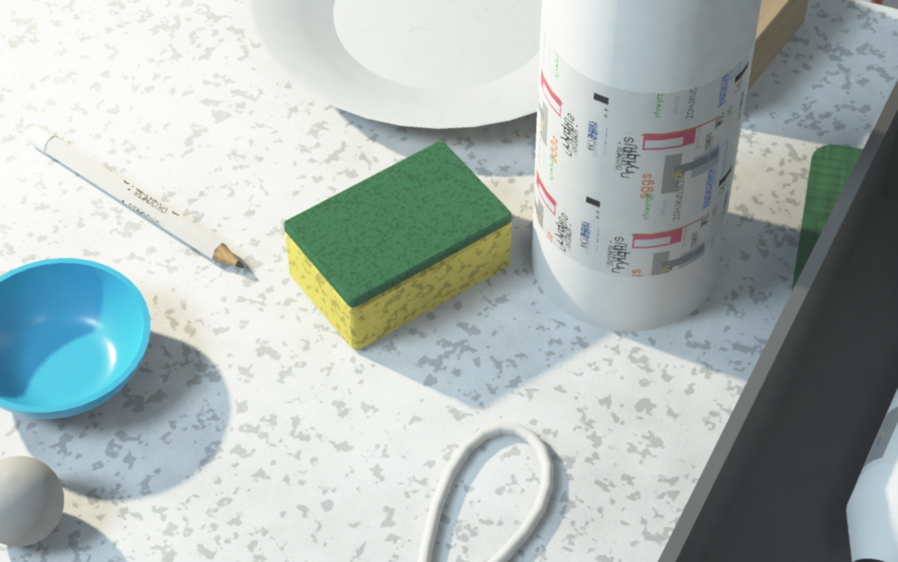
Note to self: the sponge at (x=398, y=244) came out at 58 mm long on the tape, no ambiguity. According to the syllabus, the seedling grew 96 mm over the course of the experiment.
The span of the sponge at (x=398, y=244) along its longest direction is 58 mm.
